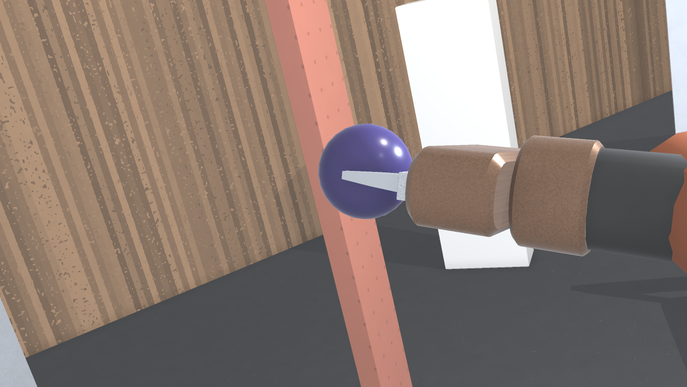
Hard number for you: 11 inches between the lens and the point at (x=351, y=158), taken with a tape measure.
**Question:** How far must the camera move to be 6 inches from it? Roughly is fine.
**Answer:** 5 inches

